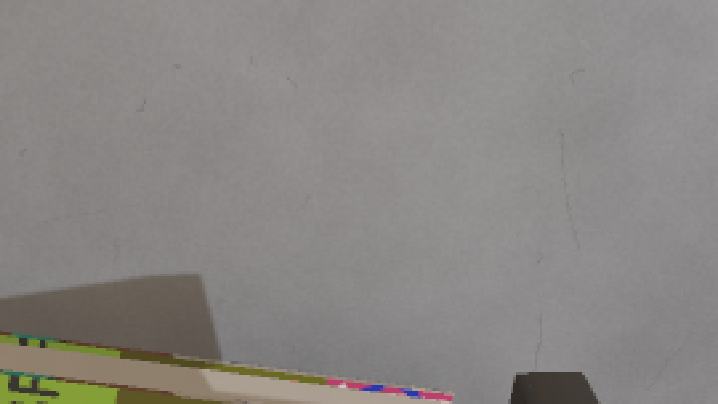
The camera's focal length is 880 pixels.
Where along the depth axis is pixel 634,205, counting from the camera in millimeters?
roughly 157 millimetres

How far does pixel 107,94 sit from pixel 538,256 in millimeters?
roughly 78 millimetres

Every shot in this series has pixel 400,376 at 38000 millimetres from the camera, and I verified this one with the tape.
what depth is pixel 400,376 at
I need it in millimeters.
That 38000 millimetres doesn't fit this picture. I'd estimate 162 millimetres.

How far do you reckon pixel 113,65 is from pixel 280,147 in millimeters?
roughly 29 millimetres

